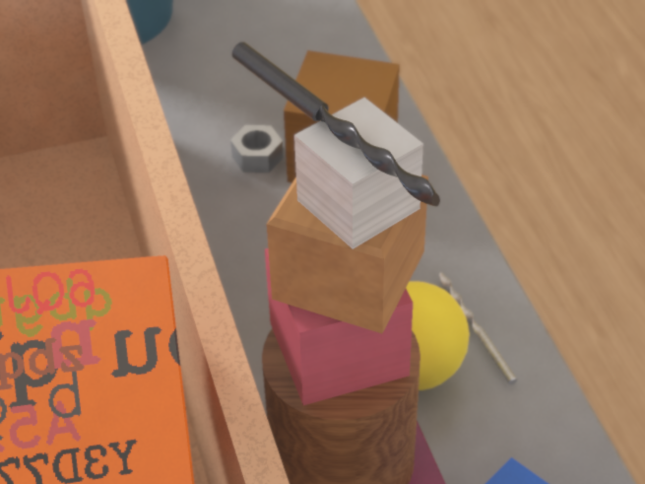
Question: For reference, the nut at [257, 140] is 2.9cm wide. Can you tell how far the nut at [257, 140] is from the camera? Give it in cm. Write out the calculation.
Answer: Physical size ≈ 2.9 cm, as given
Endpoints: (231, 148), (282, 148)
Apparent size = 282 - 231 = 51 px
Focal length ≈ 1310 px
Distance = focal length · physical size / apparent size = 1310 · 2.9 / 51 = 74.5 cm
